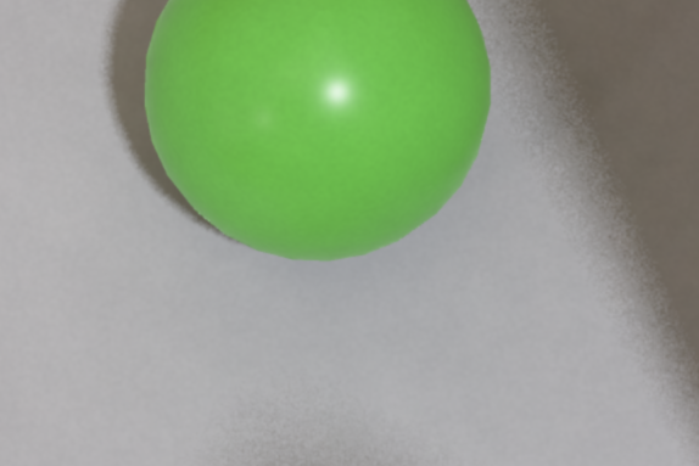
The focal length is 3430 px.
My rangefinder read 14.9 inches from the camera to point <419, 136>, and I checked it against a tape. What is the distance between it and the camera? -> It's 14.9 inches away.
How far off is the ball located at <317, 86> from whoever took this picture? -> The camera is 14.7 inches from the ball located at <317, 86>.
